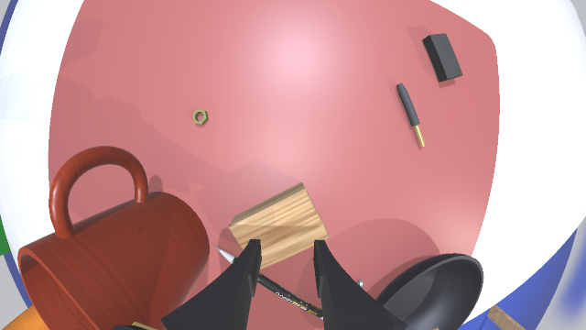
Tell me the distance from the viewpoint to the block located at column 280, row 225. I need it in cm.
Maybe 12.8cm.

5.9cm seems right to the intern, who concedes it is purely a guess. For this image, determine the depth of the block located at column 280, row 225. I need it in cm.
Estimated at 12.8cm.

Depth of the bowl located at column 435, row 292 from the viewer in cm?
16.3cm or so.

